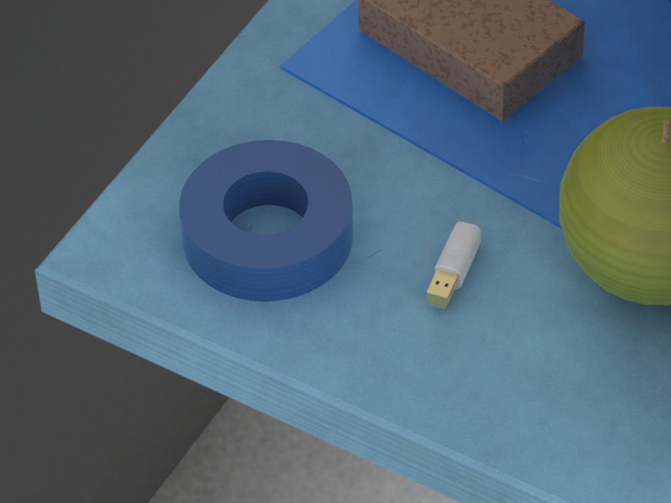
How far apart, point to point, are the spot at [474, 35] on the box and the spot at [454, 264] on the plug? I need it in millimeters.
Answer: 111 mm
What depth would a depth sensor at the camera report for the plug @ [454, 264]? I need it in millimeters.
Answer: 1000 mm
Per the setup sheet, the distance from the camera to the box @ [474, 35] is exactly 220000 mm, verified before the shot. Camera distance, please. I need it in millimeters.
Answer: It looks closer to 1064 mm, so I'd double-check that 220000 mm.
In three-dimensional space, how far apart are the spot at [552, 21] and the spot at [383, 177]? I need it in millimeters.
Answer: 94 mm
